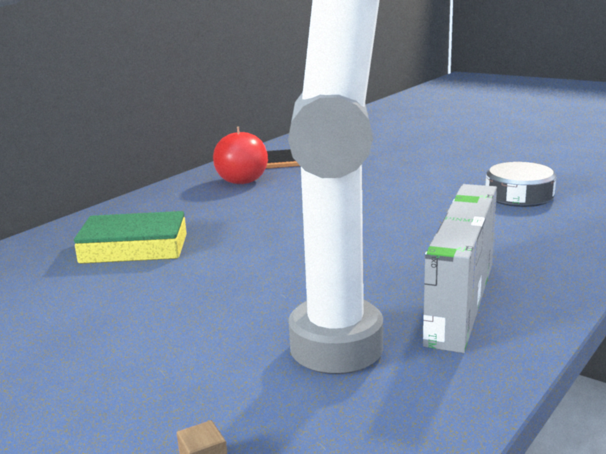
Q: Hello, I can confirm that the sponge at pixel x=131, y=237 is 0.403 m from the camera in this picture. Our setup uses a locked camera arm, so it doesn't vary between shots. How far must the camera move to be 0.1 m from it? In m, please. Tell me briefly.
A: That comes to 0.303 m.
